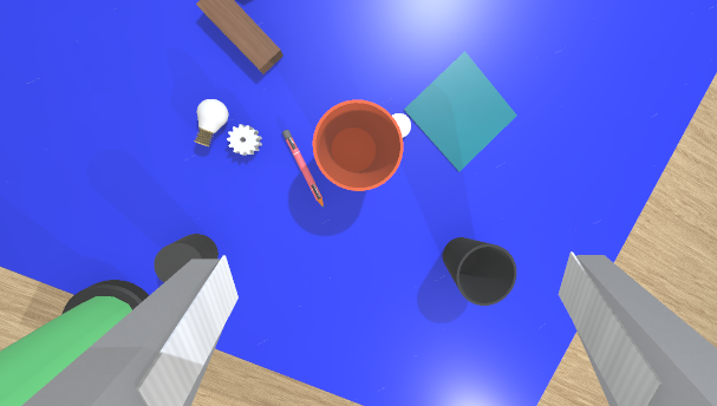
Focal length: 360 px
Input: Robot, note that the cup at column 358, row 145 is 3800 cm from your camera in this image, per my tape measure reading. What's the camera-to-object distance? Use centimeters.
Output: 3800 cm can't be right. It looks like about 45.2 cm.
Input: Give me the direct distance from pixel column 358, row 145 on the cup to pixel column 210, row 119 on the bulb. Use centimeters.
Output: 16.4 cm
